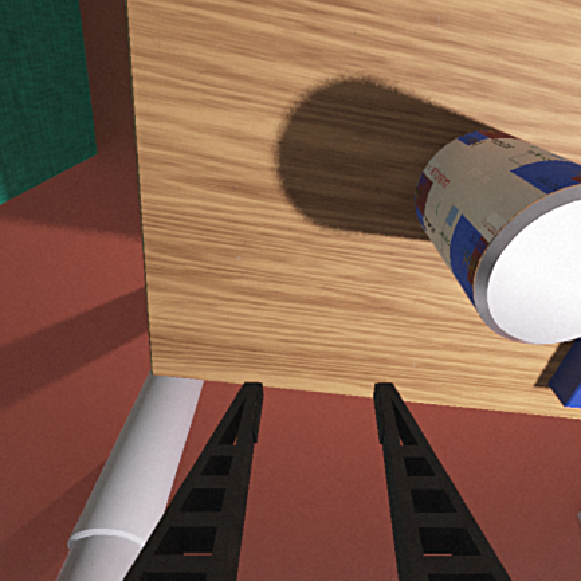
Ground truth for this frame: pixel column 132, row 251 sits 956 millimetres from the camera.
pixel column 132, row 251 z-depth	956 millimetres
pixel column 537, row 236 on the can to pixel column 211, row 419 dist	1260 millimetres
